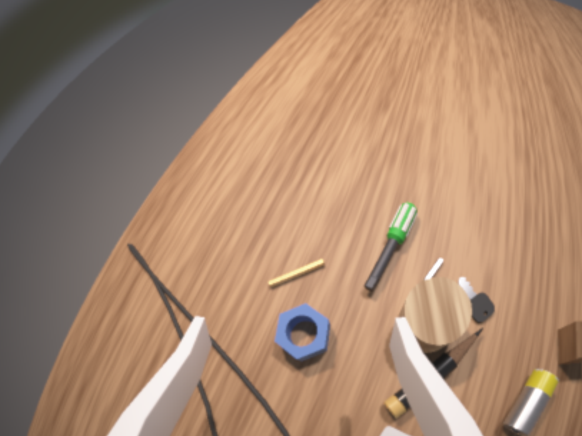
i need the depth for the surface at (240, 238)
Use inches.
11.9 in

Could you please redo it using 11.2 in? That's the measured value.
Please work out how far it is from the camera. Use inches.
11.2 in

